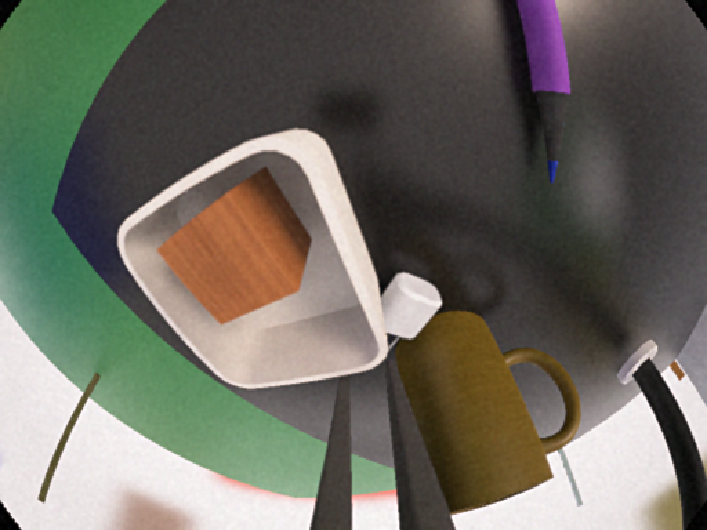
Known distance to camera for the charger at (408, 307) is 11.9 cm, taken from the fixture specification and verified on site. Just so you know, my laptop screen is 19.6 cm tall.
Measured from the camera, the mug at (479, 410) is 9.3 cm away.
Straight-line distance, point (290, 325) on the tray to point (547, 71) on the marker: 17.8 cm.
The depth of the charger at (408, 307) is 11.9 cm.
